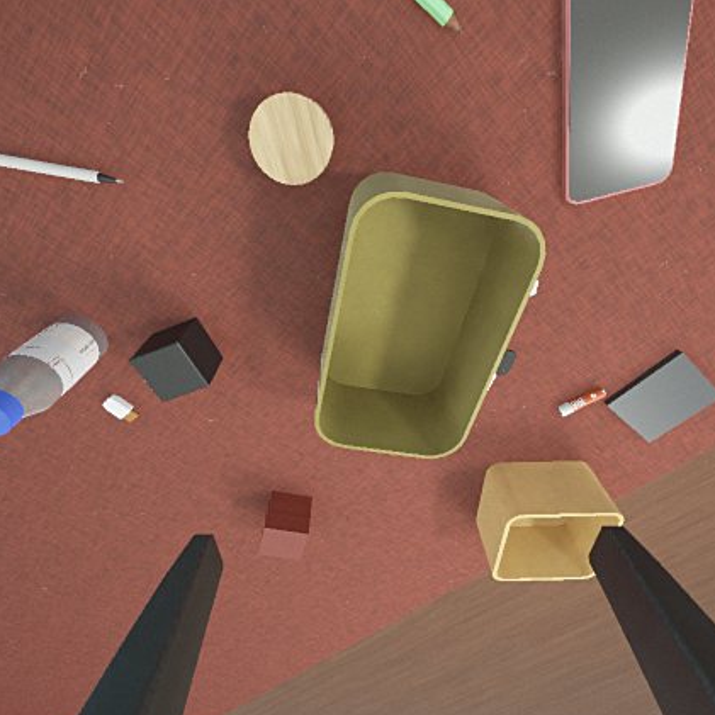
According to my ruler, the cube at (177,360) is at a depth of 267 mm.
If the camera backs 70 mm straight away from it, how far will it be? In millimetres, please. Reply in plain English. It works out to 337 mm.
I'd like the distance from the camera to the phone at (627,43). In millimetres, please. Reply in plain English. That's 202 mm.
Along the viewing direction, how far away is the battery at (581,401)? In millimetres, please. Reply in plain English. The depth is 332 mm.
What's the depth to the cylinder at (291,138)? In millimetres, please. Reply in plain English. 210 mm from the camera.
